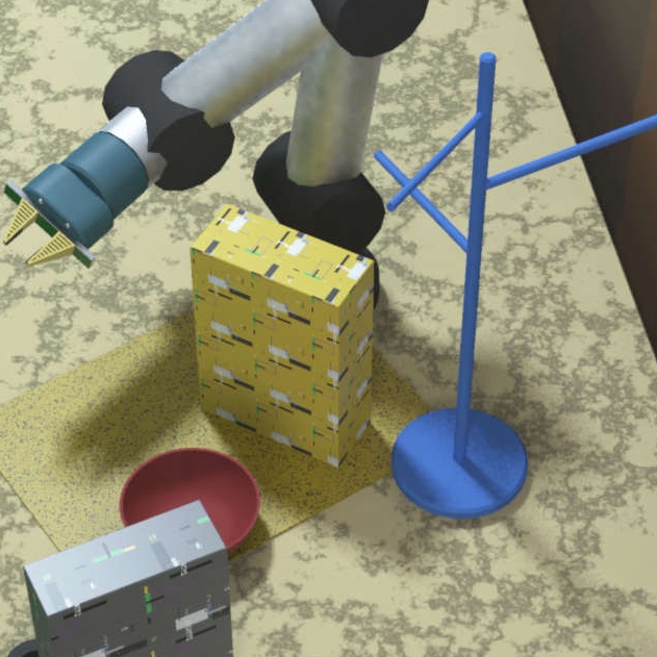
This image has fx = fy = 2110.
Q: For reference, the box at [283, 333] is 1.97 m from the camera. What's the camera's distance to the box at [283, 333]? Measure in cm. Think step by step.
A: Distance from the camera = 197.0 cm (from the question)
So the depth is 197.0 cm.
